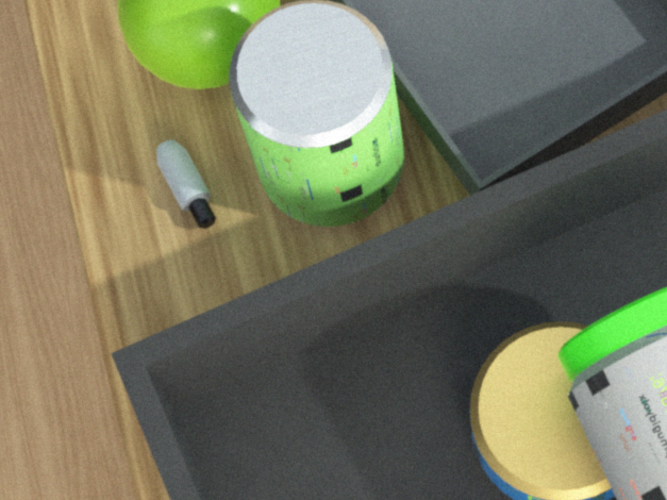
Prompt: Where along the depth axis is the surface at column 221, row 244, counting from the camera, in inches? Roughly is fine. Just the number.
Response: 37

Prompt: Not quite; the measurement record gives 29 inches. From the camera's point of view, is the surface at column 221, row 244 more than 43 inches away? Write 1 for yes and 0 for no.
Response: 0

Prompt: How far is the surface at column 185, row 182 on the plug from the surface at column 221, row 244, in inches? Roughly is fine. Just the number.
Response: 1

